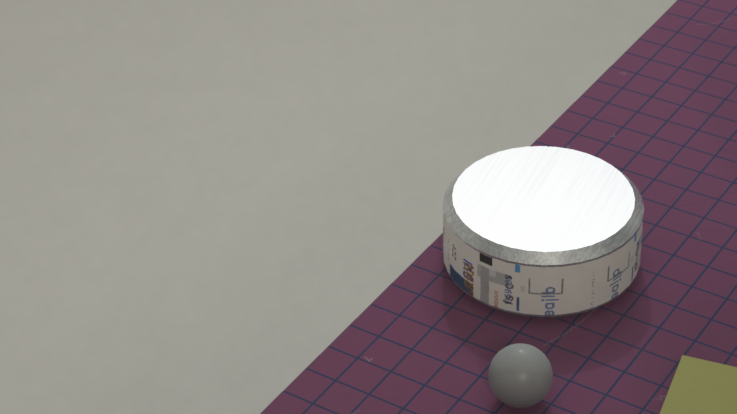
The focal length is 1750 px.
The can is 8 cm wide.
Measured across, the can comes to 8 cm.
